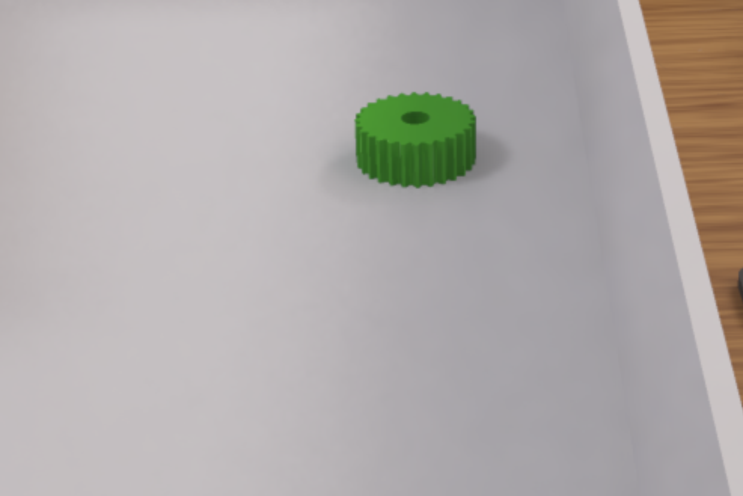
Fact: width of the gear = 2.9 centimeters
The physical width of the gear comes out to 2.9 centimeters.
